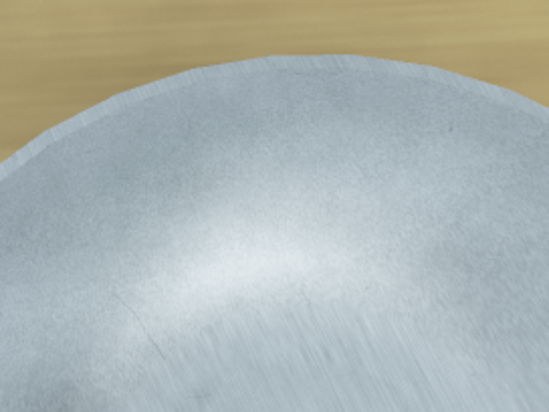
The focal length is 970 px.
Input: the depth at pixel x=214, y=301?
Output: around 21.7 cm
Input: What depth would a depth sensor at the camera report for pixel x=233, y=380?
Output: around 21.4 cm
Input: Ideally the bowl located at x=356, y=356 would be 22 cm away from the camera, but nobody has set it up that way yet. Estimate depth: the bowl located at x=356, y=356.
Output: around 21.6 cm
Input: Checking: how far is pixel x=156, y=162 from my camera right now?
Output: around 20.4 cm
